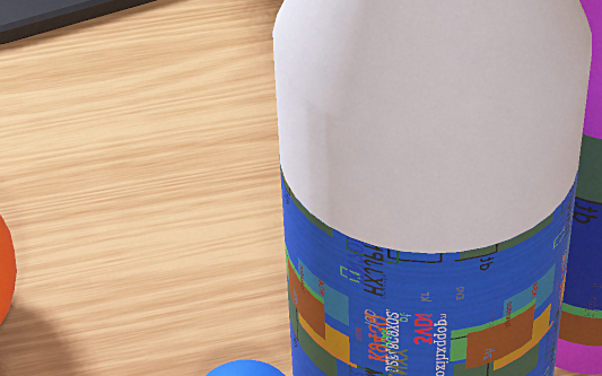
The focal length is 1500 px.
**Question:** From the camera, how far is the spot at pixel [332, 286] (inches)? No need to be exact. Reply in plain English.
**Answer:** Roughly 15 inches from the viewpoint.

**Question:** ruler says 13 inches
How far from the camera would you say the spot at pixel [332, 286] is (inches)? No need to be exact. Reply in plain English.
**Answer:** It's 13 inches away.

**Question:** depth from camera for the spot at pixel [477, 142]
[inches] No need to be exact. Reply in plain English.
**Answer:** That's 11 inches.

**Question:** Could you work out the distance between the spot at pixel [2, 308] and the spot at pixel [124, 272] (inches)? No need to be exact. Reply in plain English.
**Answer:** I get 2 inches.

